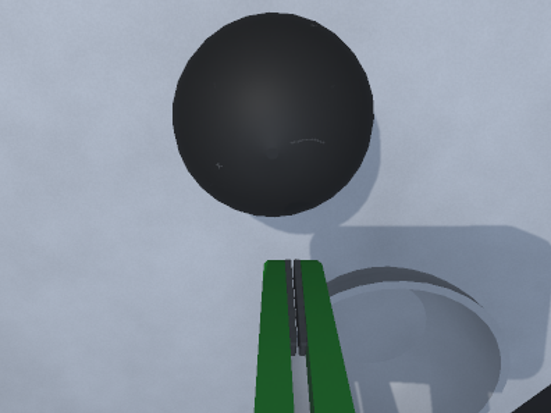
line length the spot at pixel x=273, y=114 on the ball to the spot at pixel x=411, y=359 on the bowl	14.3 cm.
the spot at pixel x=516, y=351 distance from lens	21.8 cm.
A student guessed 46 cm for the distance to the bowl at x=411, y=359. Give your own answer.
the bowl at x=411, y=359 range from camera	21.2 cm.
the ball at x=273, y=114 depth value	11.4 cm.
